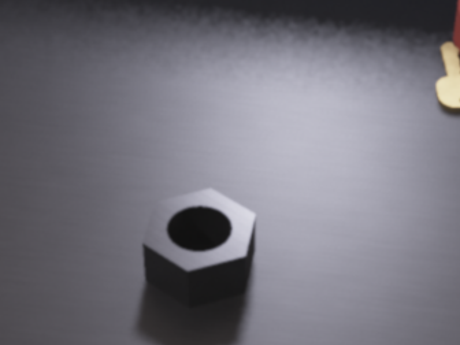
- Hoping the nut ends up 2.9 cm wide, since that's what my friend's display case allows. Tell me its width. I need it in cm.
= 4.1
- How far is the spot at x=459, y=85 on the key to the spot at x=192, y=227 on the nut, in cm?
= 14.8
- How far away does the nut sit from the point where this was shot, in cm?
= 53.1
